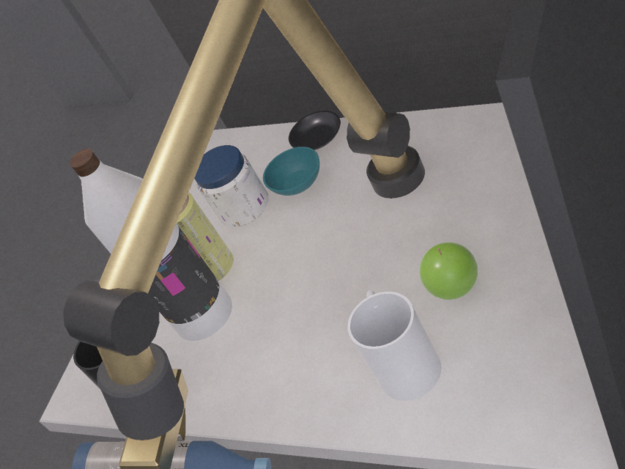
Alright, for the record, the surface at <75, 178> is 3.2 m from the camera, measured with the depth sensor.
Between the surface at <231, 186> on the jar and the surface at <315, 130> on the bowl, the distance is 0.205 m.
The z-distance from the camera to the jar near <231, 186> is 1.298 m.
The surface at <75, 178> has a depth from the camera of 3.2 m.
